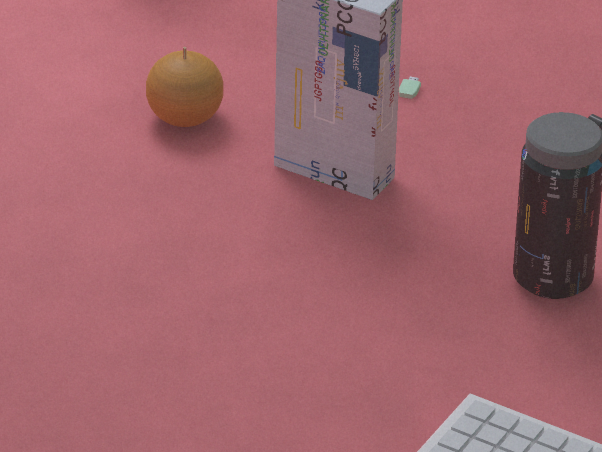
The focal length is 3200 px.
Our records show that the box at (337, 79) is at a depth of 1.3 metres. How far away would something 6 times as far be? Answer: 7.8 metres.
